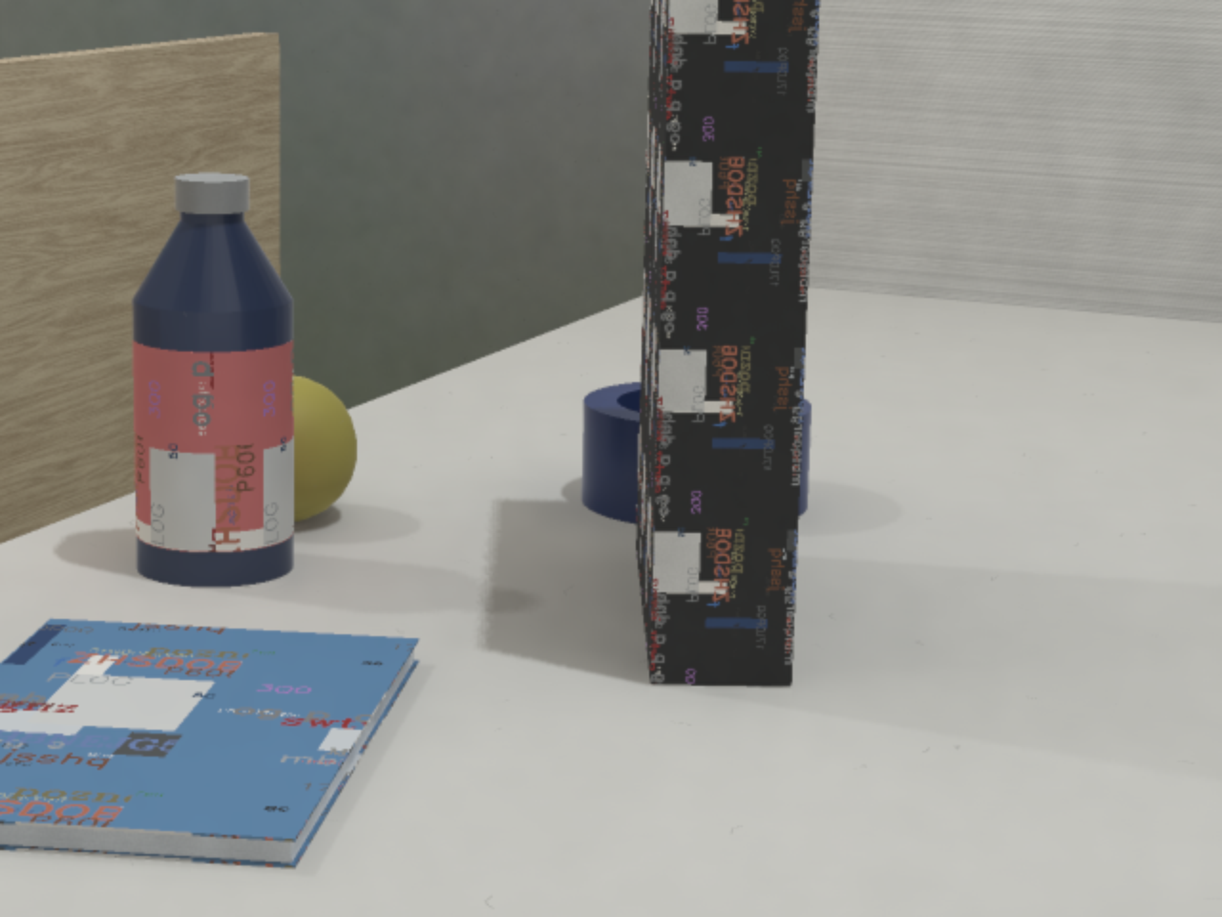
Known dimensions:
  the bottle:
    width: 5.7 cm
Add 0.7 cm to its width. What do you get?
6.4 cm.
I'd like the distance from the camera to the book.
77.1 cm.
